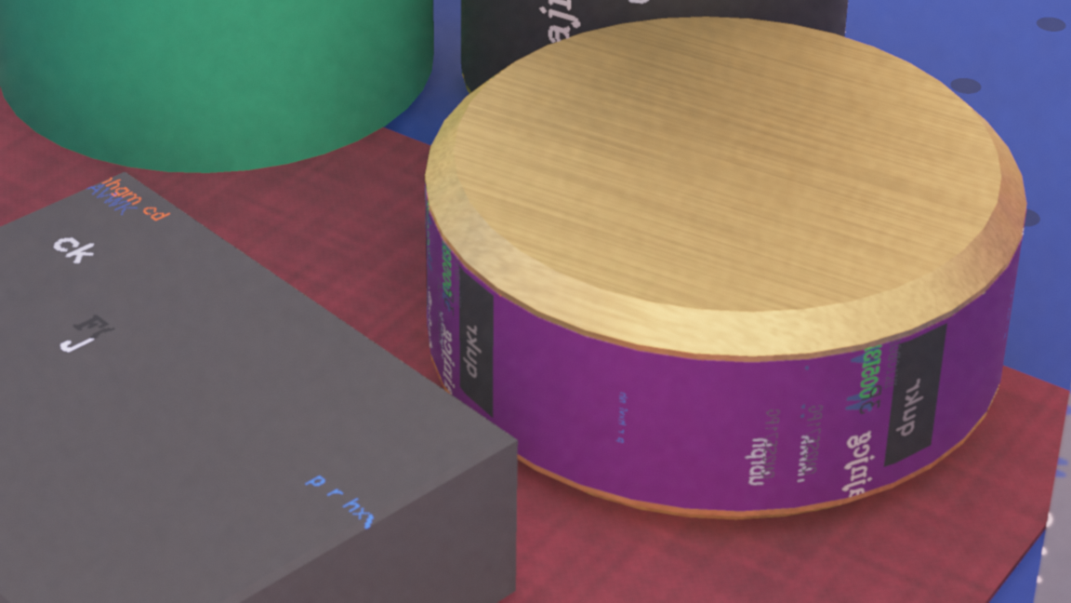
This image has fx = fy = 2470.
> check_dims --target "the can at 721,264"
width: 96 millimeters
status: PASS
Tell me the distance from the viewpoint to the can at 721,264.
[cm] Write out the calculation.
Actual span ~ 9.6 cm (from the question)
Edge pixels: (426, 252), (1014, 283)
Span in the image = sqrt((1014 - 426)**2 + (283 - 252)**2) = 589 px
Depth = focal length * actual span / span in the image = 2470 * 9.6 / 589 = 40.3 cm
